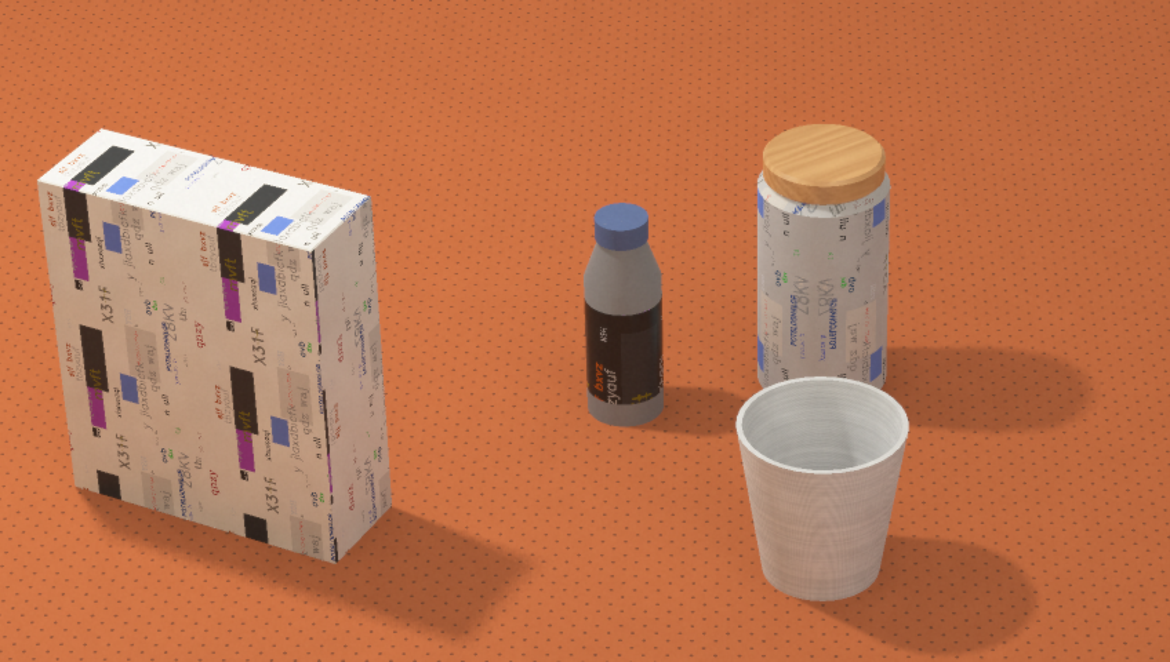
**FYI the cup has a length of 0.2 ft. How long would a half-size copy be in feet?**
0.1 ft

